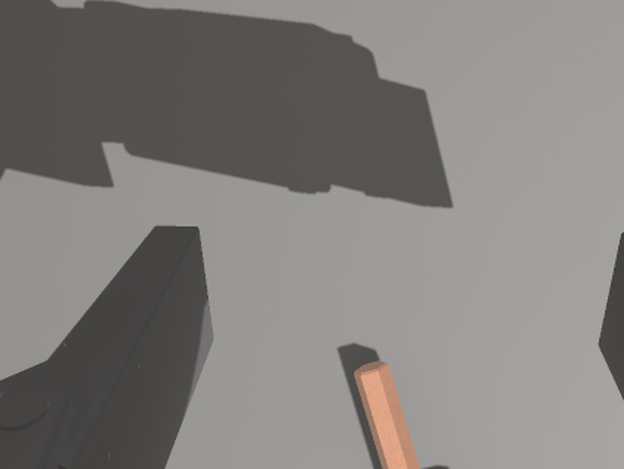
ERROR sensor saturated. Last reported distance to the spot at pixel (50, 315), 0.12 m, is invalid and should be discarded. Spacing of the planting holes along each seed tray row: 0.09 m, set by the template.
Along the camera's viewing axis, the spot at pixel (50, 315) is 0.16 m out.
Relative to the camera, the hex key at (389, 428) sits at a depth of 0.14 m.
